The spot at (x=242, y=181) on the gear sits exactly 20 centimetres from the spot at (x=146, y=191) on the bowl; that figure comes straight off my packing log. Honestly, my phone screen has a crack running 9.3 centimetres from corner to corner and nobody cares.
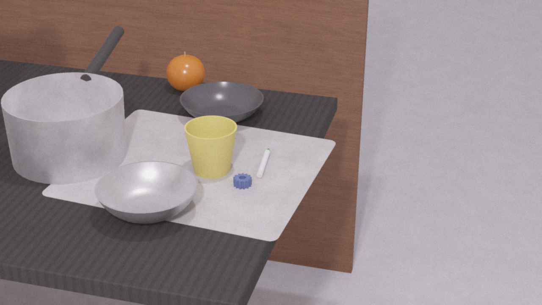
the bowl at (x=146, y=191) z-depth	177 centimetres.
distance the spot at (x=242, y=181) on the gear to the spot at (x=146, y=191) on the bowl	20 centimetres.
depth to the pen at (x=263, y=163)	187 centimetres.
